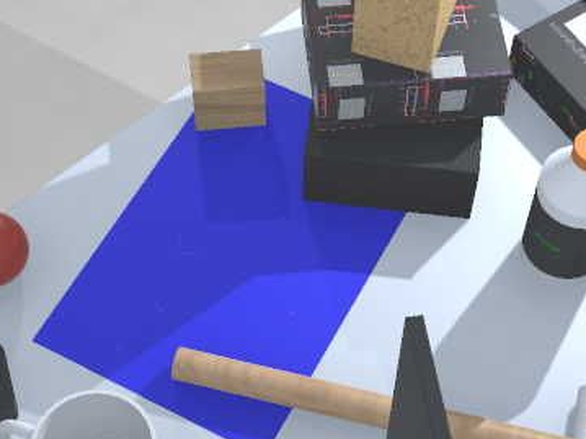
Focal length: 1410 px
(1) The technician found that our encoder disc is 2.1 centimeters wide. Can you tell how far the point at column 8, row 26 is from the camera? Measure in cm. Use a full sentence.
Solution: The depth of the point at column 8, row 26 is 230.7 centimeters.
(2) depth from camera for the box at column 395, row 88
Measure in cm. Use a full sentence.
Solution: The depth at the box at column 395, row 88 is 107.8 centimeters.
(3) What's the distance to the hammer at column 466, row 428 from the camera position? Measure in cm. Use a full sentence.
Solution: The depth at the hammer at column 466, row 428 is 102.6 centimeters.
